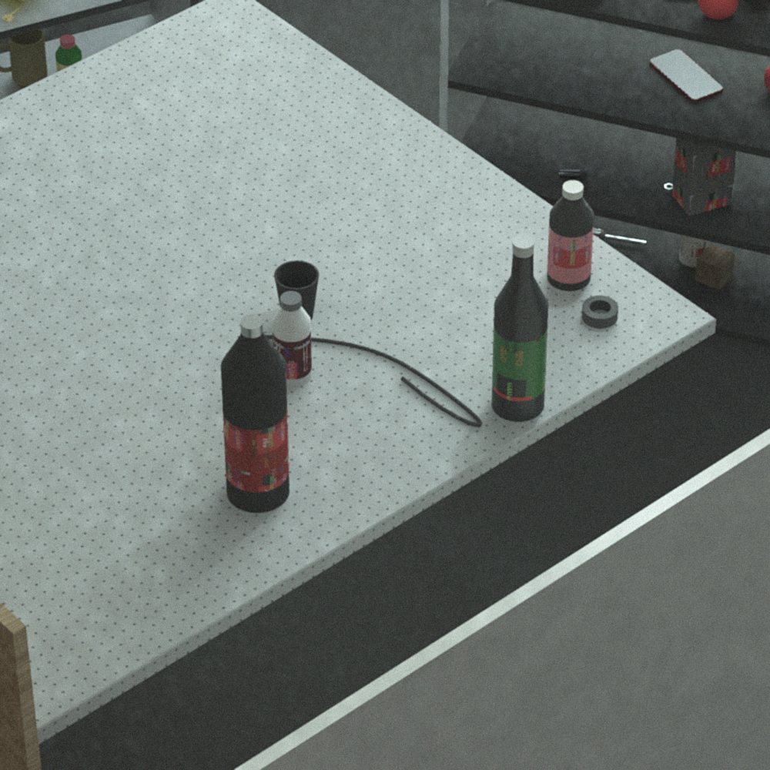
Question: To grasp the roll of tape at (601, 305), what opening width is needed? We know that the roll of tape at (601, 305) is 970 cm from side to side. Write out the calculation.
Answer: 970 cm can't be right, so I'll go by the picture.
Depth ≈ 478.2 cm
Edges: (582, 312), (617, 312)
Apparent span = 617 − 582 = 35 px
Focal length ≈ 3260 px
True span = depth × apparent span / focal length = 478.2 × 35 / 3260 = 5.1 cm
